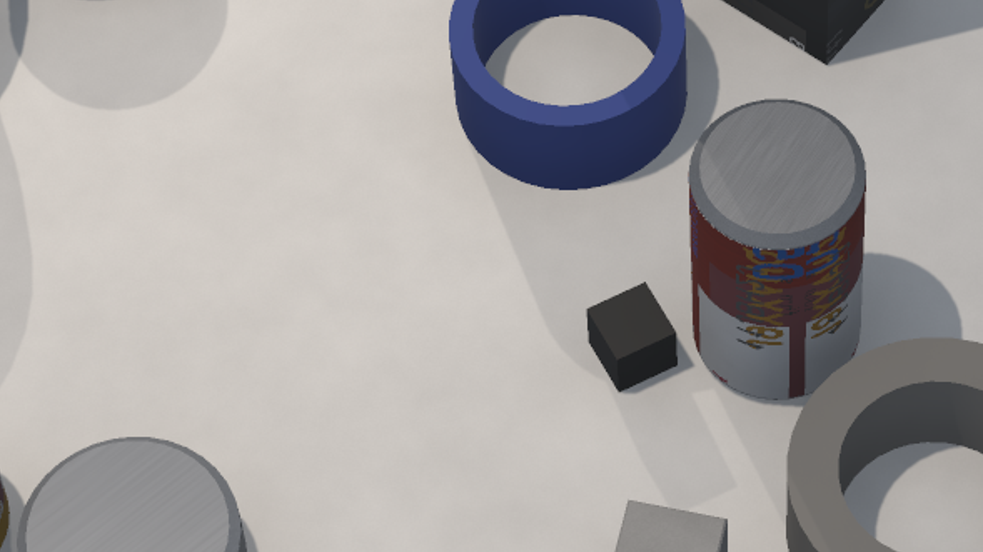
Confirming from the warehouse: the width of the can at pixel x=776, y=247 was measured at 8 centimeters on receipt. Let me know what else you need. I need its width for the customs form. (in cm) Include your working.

Actual size ≈ 8.0 cm (as stated)
So the width is 8.0 cm.
